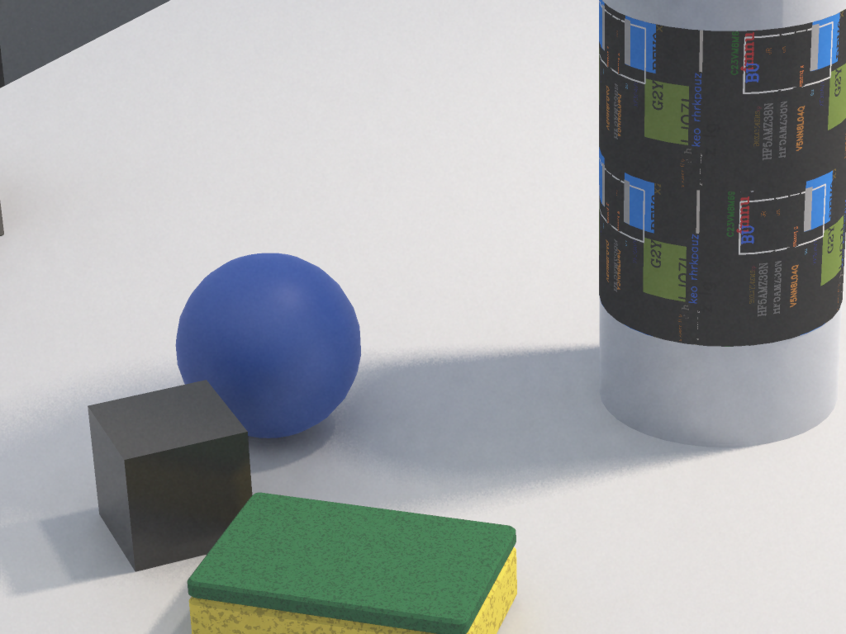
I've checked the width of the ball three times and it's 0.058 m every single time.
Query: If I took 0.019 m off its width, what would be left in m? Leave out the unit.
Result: 0.039
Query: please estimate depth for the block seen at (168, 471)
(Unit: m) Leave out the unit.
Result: 0.667
